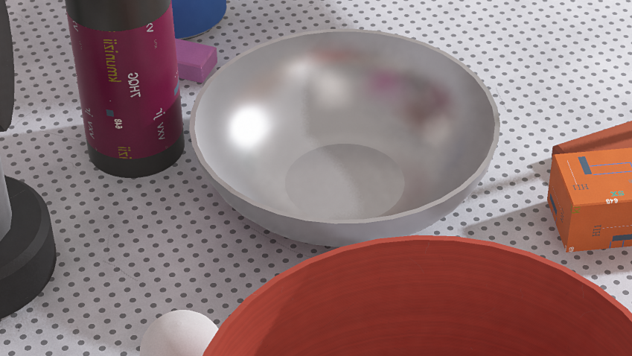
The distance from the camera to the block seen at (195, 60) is 0.909 meters.
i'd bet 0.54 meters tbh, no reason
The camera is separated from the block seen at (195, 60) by 0.909 meters.
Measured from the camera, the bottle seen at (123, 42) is 0.779 meters away.
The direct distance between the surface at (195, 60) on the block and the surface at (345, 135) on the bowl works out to 0.116 meters.
